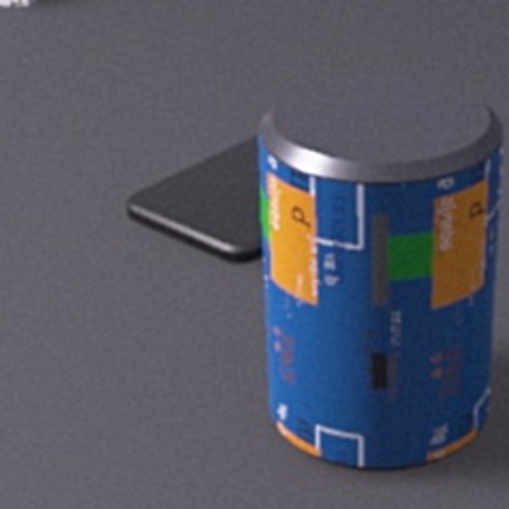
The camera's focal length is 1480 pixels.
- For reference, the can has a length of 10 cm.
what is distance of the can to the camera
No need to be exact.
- approx. 34 cm
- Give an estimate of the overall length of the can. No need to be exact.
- 10 cm
